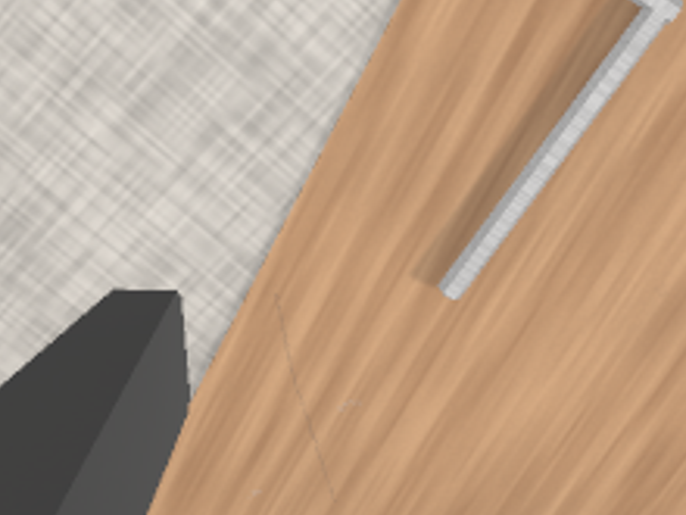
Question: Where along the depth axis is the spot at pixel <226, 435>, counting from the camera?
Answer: Approximately 20.6 cm.

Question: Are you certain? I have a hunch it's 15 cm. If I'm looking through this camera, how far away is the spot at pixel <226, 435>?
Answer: Approximately 20.6 cm.

